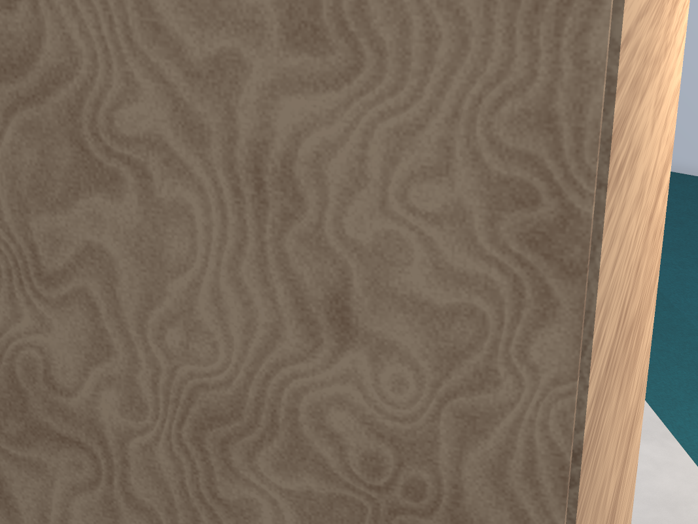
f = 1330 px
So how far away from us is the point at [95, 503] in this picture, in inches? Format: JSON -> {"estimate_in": 21}
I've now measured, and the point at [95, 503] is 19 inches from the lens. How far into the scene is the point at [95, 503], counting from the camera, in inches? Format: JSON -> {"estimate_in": 19}
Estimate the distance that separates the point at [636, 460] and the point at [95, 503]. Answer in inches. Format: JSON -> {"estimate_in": 17.3}
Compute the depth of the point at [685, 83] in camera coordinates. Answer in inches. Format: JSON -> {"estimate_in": 145.4}
